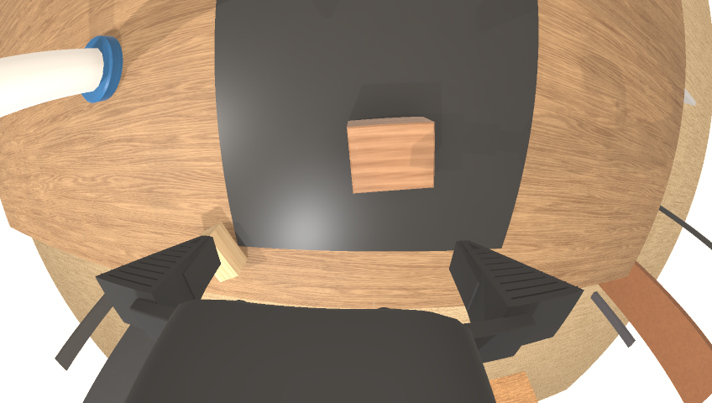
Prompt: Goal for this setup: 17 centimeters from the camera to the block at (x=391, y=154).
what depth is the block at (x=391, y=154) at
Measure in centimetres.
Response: 21 centimeters

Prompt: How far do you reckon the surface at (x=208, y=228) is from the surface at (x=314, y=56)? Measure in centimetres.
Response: 23.7 centimeters

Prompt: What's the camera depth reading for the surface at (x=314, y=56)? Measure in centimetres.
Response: 21.4 centimeters

